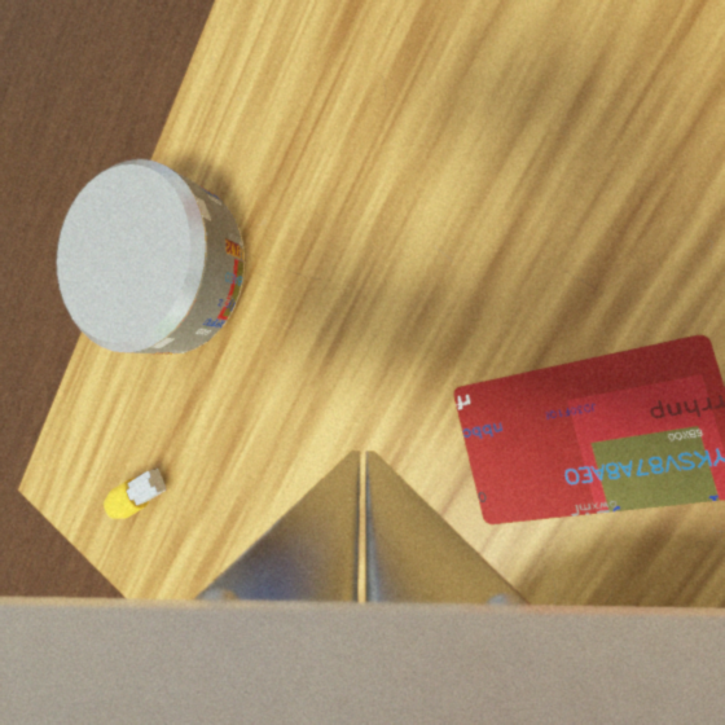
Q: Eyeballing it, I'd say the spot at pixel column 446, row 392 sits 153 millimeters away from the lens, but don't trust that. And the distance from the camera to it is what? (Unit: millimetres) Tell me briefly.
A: Approximately 172 mm.
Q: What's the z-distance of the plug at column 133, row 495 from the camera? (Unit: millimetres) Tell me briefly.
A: Roughly 211 mm from the viewpoint.
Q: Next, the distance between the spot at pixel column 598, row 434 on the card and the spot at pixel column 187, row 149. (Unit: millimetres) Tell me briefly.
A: About 228 mm.
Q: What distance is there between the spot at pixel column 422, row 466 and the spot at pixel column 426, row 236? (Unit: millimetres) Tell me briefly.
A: Just about 94 mm.
